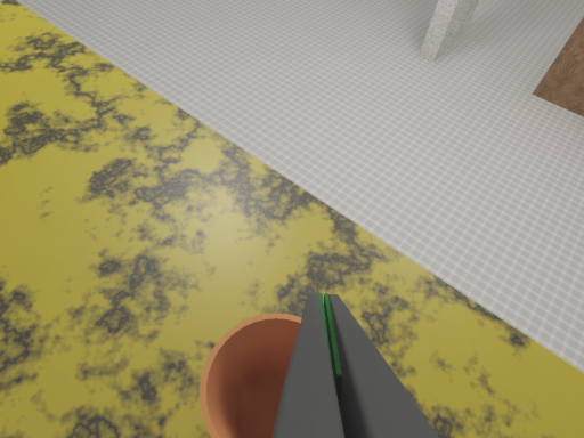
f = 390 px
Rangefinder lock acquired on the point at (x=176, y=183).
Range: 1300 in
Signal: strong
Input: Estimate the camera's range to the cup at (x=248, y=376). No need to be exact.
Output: Its depth is about 10 in.
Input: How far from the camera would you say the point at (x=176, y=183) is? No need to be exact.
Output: That 1300 in doesn't fit this picture. I'd estimate 14 in.
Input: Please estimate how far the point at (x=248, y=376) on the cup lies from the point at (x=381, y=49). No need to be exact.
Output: The distance is about 90 in.
